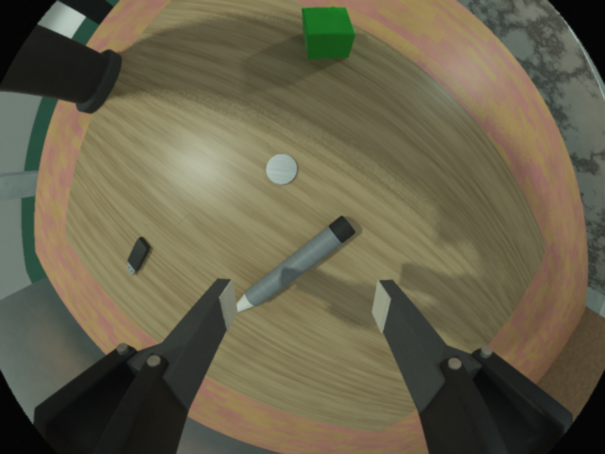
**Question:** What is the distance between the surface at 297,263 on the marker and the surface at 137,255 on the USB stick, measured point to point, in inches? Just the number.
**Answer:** 6.4

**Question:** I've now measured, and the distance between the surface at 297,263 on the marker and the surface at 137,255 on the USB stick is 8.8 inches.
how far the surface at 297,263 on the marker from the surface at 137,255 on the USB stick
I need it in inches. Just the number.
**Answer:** 8.8

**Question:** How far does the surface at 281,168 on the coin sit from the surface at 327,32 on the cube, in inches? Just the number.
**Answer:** 5.9

